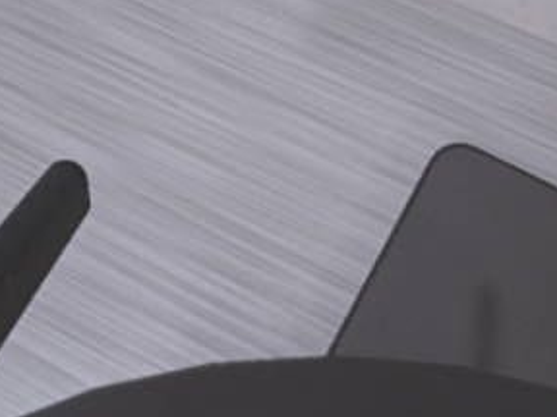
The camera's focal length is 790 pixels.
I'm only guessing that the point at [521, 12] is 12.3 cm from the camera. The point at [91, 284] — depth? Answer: It's roughly 23.4 cm from the lens.
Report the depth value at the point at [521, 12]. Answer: Maybe 23.8 cm.
